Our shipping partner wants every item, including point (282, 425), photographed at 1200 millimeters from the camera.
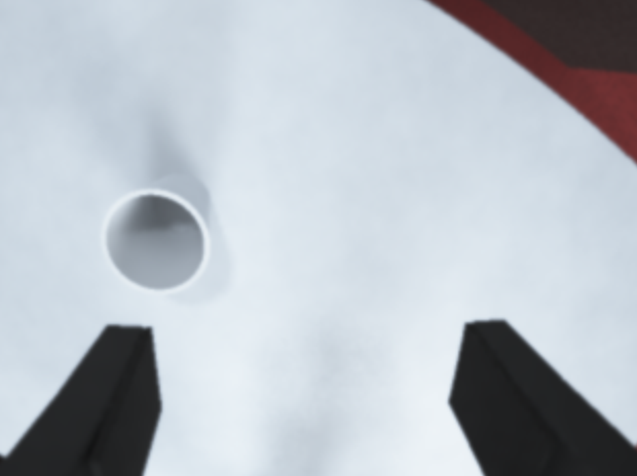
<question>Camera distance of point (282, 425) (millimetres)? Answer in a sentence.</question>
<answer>Point (282, 425) sits 452 millimeters from the camera.</answer>
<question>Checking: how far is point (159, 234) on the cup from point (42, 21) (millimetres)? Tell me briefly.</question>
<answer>Straight-line distance, point (159, 234) on the cup to point (42, 21): 194 millimeters.</answer>
